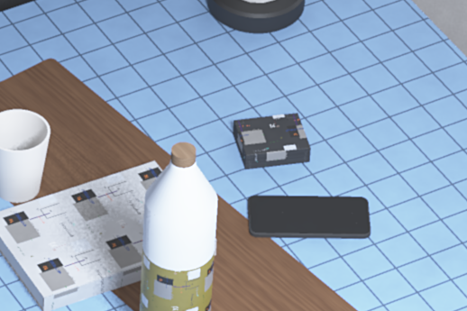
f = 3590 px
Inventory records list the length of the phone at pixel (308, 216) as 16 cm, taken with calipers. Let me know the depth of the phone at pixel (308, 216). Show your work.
True span ≈ 16.0 cm (your figure)
Endpoints: (248, 216), (368, 217)
Apparent span = √((368 - 248)² + (217 - 216)²) = 120 px
Distance = focal length × true span / apparent span = 3590 × 16.0 / 120 = 478.7 cm
